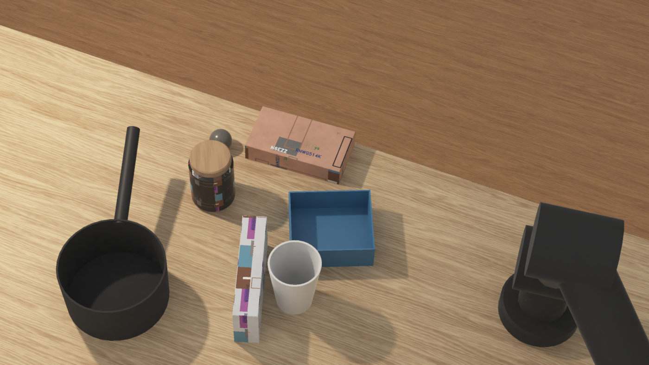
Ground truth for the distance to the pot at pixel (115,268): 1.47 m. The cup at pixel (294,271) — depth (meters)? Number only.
1.45
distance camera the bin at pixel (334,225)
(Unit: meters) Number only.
1.51
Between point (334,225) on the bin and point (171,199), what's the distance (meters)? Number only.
0.2
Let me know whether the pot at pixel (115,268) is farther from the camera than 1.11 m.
Yes
